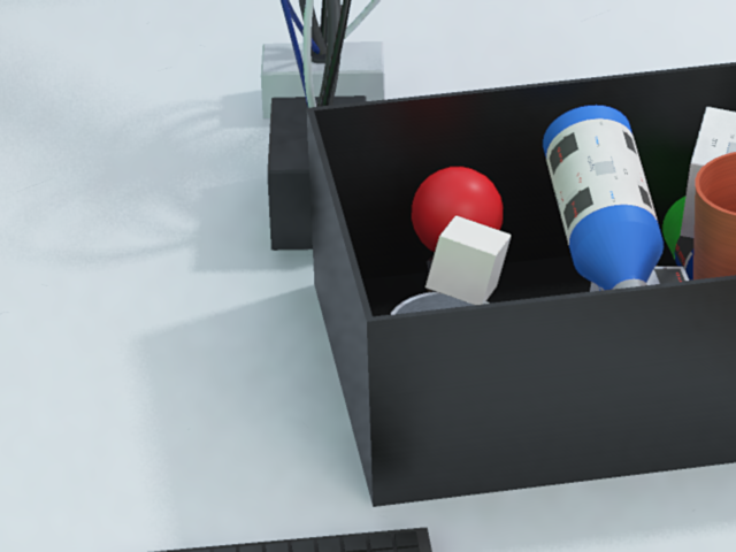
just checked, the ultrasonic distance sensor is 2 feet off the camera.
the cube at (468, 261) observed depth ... 8.4 feet.
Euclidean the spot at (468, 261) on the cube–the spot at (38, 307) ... 1.4 feet.
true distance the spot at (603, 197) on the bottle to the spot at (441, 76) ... 1.7 feet.
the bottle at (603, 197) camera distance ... 8.5 feet.
